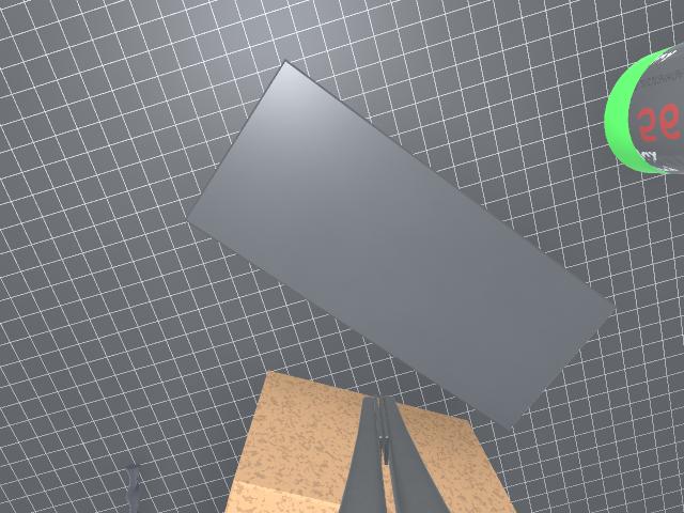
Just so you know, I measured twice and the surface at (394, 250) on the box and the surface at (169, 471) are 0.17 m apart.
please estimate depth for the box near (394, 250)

The camera is 0.15 m from the box near (394, 250).

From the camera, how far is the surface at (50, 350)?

It's 0.2 m away.

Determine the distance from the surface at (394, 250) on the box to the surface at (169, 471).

Using the given value, 0.17 m.

